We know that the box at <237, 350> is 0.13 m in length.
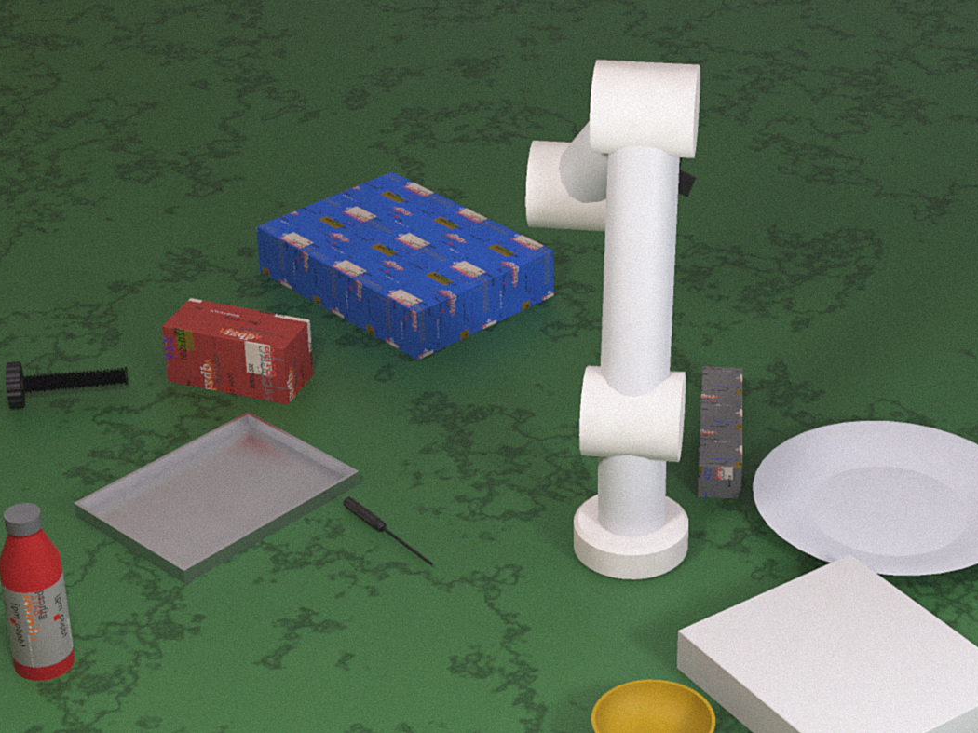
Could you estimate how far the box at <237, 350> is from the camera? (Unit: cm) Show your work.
Actual span = 13.0 cm, as given
Edges: (163, 337), (312, 364)
Span in pixels = √((312 − 163)² + (364 − 337)²) = 151 px
Focal length ≈ 2230 px
Distance = focal length × actual span ÷ span in pixels = 2230 × 13.0 ÷ 151 = 192.0 cm
